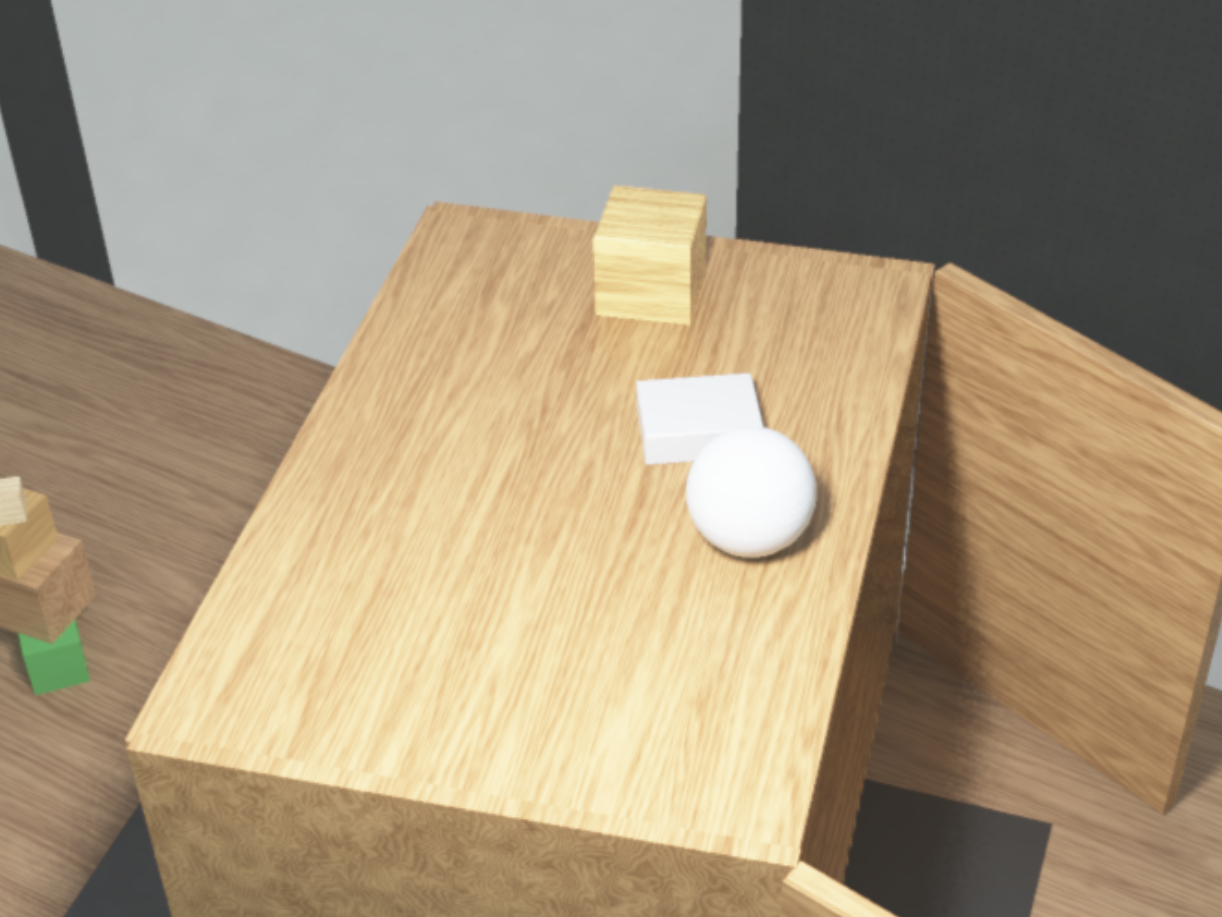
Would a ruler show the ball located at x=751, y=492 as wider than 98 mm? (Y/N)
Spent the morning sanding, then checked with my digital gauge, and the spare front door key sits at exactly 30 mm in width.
N
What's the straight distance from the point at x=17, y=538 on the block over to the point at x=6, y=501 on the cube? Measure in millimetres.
30
